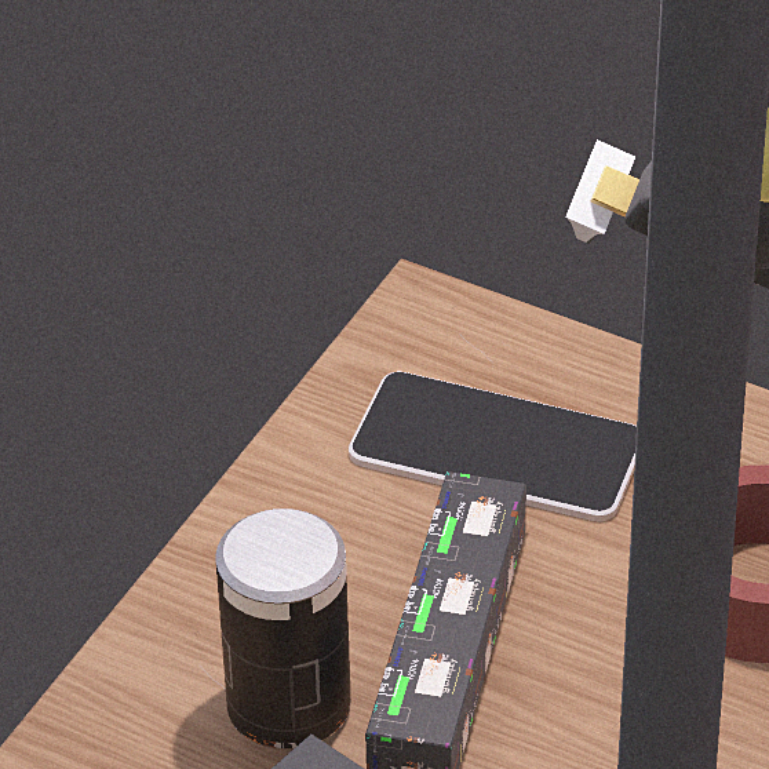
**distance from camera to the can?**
I'd estimate 170 centimeters.

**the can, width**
Something like 6 centimeters.

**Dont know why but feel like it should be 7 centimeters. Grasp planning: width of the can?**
My estimate is 6 centimeters.

